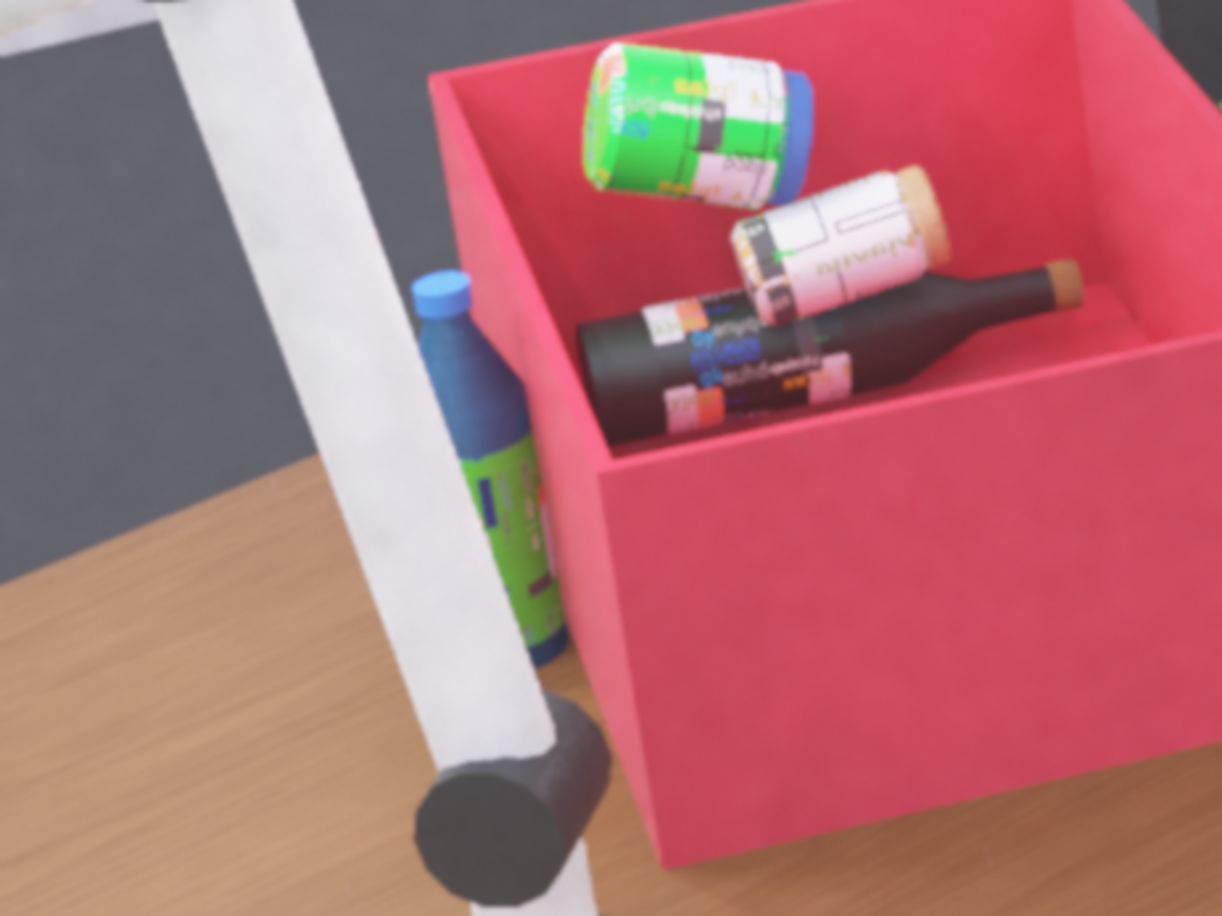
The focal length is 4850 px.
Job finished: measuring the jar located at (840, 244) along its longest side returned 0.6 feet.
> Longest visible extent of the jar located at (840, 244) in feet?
0.6
